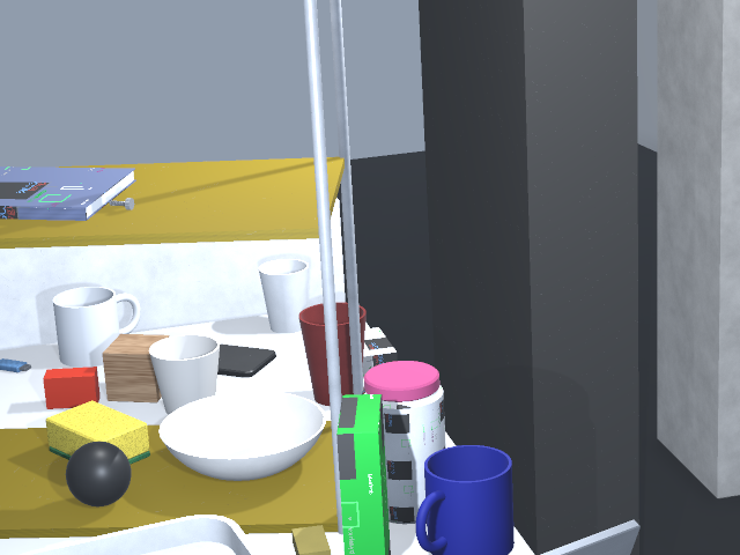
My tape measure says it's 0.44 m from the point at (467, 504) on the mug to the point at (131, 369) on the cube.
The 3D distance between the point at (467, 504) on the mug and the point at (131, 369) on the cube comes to 0.44 m.
